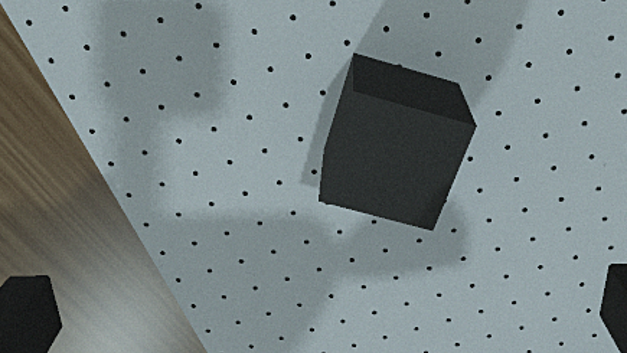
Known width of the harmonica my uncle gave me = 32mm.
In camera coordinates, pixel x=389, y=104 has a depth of 185mm.
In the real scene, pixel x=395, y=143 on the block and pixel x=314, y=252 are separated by 80mm, point to point.
